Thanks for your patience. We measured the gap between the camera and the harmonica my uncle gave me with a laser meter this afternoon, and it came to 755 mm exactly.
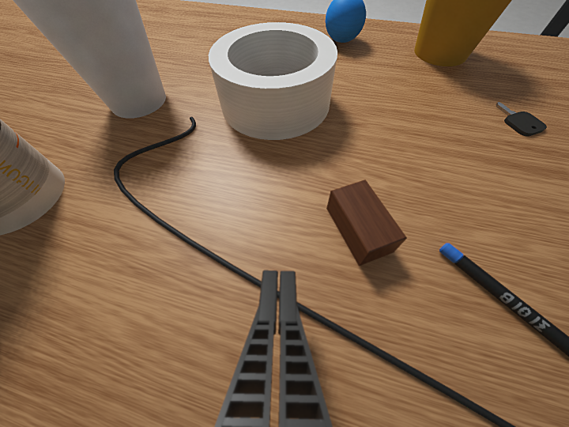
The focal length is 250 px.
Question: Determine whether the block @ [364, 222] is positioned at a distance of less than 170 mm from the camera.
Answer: yes

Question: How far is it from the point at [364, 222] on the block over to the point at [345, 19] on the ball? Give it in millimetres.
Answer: 256 mm

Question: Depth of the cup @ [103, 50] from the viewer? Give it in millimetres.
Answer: 183 mm

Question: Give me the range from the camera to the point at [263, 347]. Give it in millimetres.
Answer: 88 mm

